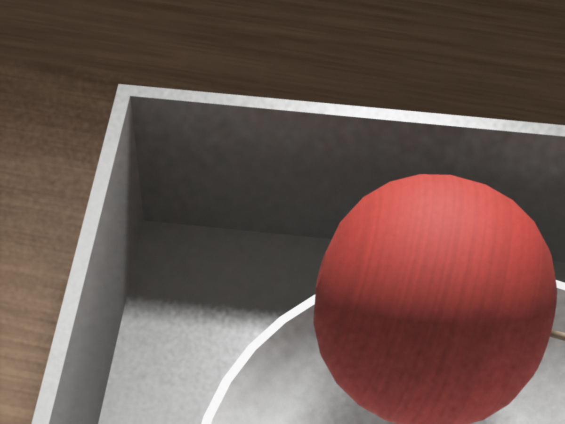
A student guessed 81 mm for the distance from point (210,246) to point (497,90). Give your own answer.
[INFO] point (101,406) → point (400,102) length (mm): 188
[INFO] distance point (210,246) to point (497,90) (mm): 146
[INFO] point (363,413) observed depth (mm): 532
